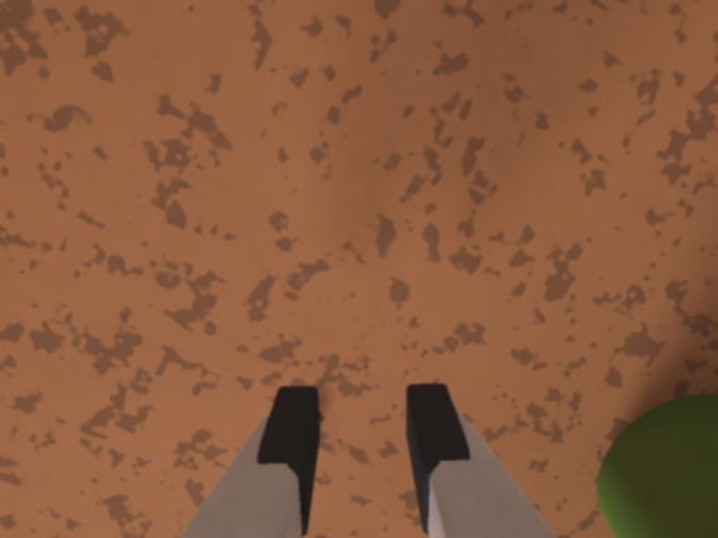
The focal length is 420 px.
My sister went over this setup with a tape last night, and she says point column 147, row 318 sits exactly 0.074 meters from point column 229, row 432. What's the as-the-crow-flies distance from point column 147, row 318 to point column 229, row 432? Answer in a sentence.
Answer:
The Euclidean distance from point column 147, row 318 to point column 229, row 432 measures 0.074 meters.
